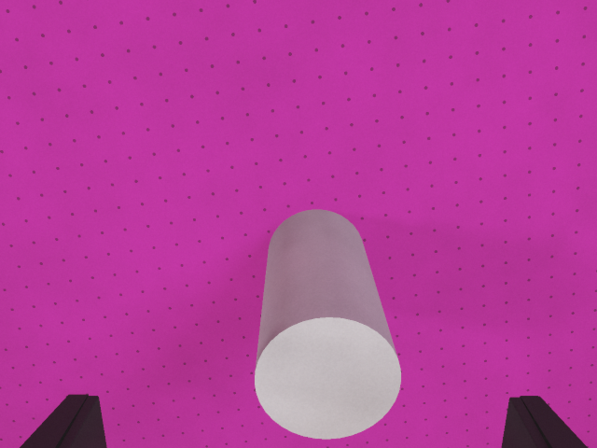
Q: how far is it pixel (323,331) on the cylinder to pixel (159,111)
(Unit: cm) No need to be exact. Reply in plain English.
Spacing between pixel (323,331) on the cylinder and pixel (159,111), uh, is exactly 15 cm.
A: 15 cm, going by the figure you gave.
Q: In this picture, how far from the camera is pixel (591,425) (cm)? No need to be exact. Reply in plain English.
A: Depth: 35 cm.
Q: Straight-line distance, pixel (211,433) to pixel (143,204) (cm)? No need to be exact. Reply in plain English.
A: 16 cm
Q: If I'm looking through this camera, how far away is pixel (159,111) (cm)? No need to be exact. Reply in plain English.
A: 28 cm.
